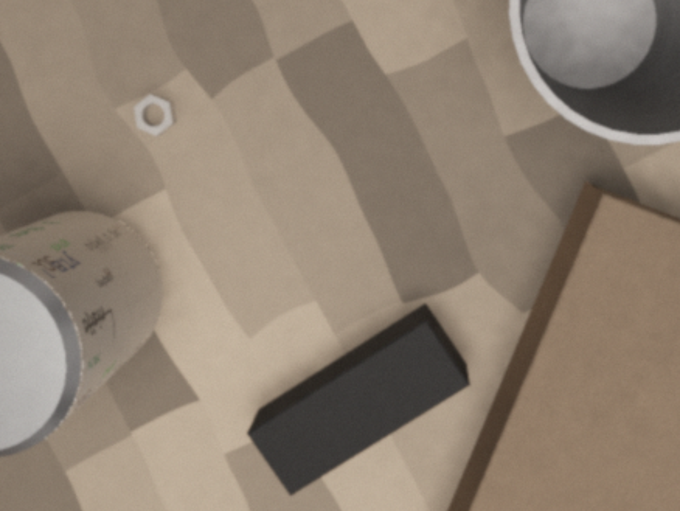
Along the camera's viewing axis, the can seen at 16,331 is 0.32 metres out.
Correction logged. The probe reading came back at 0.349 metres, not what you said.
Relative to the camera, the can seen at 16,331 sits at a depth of 0.349 metres.
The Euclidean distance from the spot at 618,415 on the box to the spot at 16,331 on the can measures 0.258 metres.
